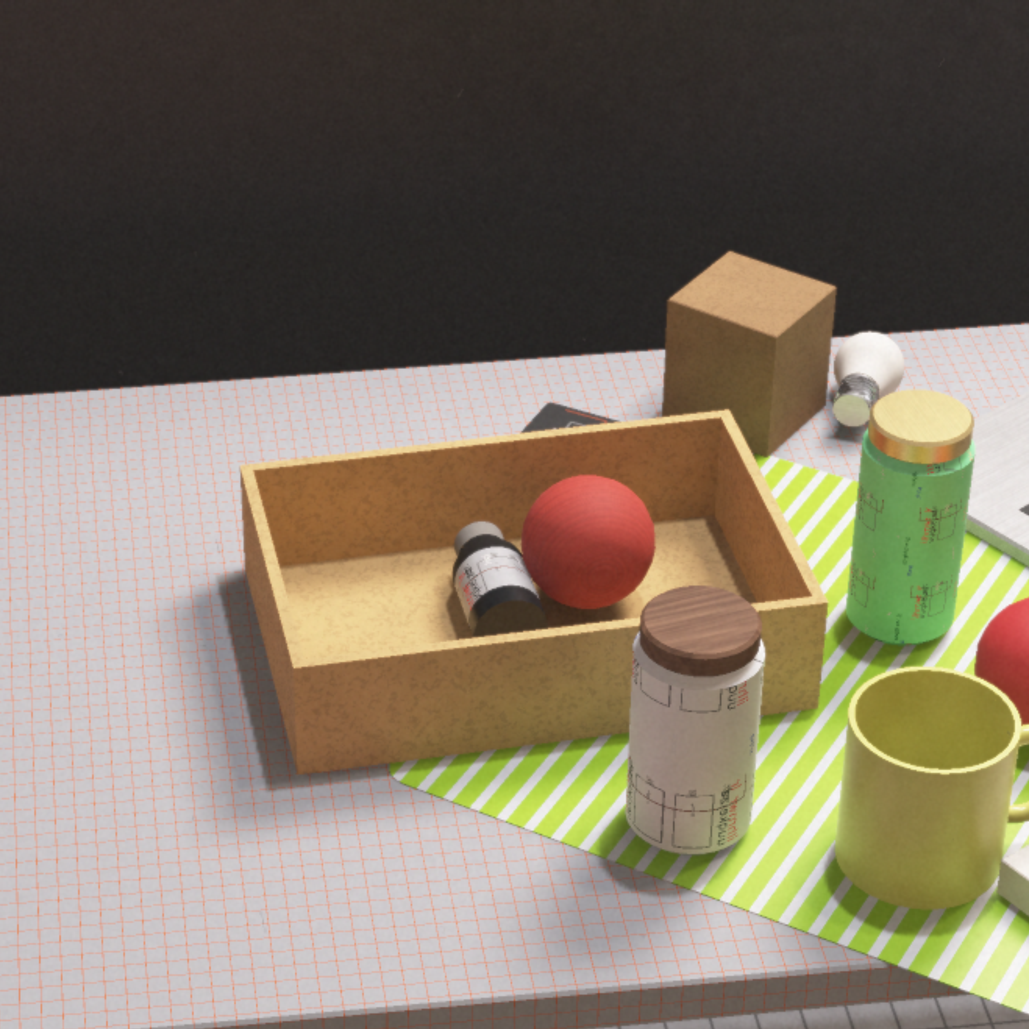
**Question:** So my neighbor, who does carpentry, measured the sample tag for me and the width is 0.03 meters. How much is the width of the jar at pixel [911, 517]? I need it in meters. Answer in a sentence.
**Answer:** The width across the jar at pixel [911, 517] works out to 0.06 meters.

